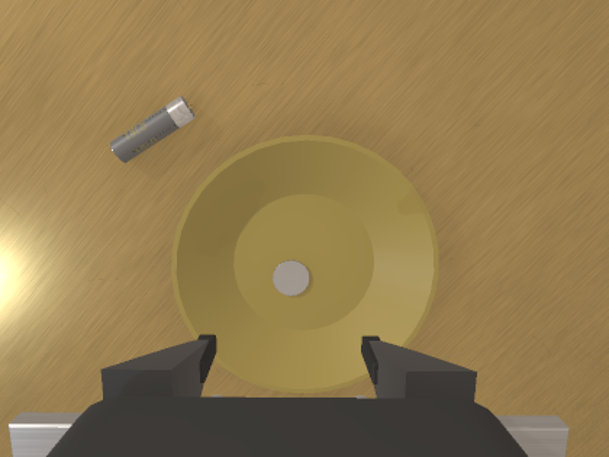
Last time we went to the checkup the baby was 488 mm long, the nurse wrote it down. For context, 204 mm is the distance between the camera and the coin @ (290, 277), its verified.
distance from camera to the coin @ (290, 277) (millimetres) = 204
